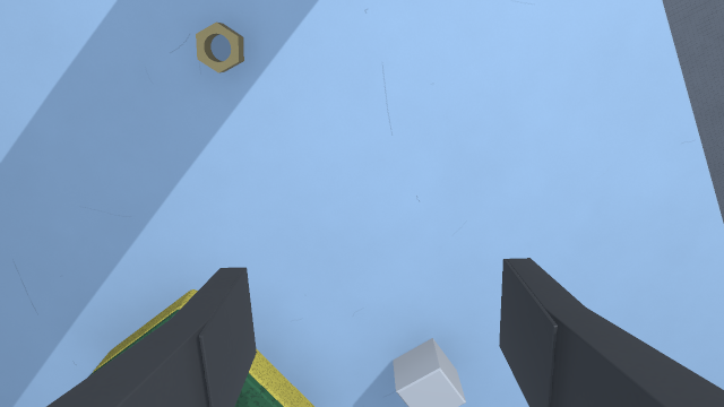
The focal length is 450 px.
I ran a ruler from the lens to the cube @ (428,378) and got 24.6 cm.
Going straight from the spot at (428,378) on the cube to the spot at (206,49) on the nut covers 20.2 cm.
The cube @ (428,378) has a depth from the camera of 24.6 cm.
